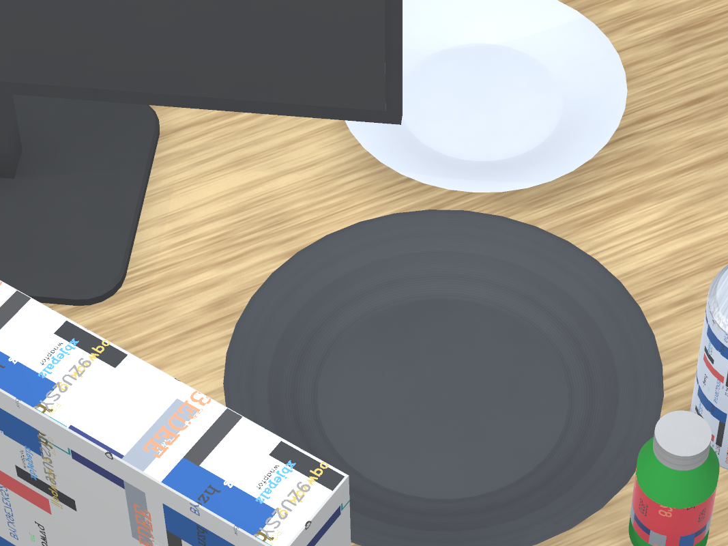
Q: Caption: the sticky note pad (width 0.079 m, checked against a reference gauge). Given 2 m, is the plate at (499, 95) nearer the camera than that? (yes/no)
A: Yes
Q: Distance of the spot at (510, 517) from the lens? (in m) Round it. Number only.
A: 1.3
